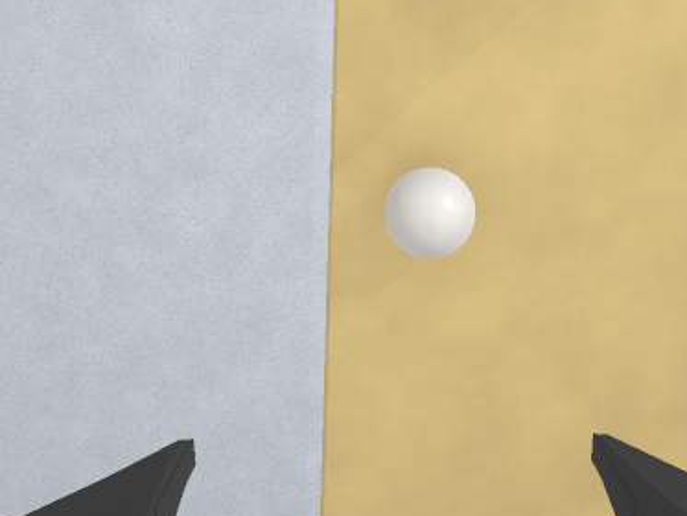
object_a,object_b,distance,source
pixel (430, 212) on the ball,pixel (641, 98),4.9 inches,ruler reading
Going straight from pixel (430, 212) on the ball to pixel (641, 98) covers 4.9 inches.
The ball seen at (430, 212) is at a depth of 11.2 inches.
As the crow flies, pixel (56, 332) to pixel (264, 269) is 14.5 inches.
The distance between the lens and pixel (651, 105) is 12.2 inches.
